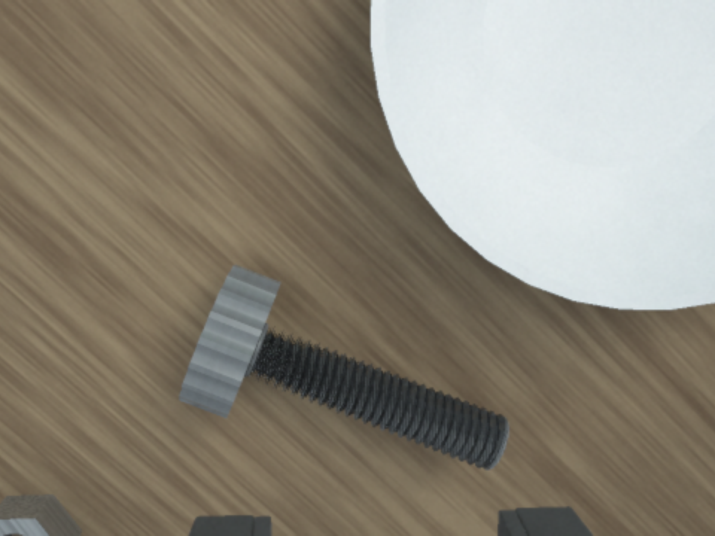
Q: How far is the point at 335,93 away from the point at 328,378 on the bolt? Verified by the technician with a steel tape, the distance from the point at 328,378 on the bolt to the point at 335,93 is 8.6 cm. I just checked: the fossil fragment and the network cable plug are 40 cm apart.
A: A straight line from the point at 328,378 on the bolt to the point at 335,93 would be 8.6 cm long.
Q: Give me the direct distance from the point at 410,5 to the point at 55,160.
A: The distance from the point at 410,5 to the point at 55,160 is 11.8 cm.
